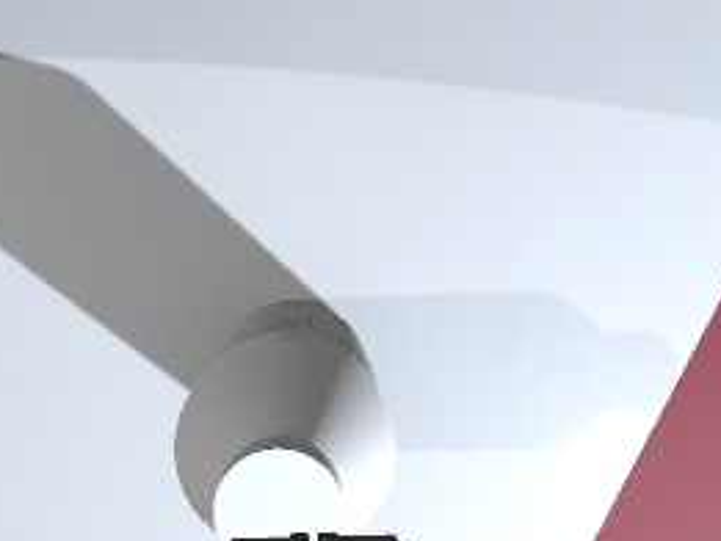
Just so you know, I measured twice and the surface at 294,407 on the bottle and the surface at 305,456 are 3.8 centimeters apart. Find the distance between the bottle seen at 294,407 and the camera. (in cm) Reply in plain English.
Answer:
The camera is 29.3 centimeters from the bottle seen at 294,407.
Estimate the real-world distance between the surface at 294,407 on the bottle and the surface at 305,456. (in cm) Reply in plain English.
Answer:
Straight line: 3.8 centimeters.
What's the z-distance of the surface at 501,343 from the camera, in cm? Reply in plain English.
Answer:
The depth is 48.8 centimeters.
